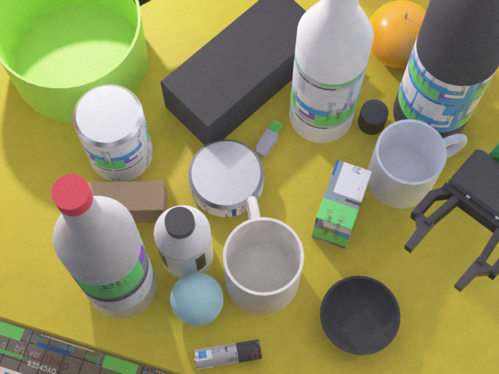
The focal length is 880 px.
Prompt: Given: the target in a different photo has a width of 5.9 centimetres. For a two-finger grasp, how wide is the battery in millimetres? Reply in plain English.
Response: I'd estimate 20 mm.

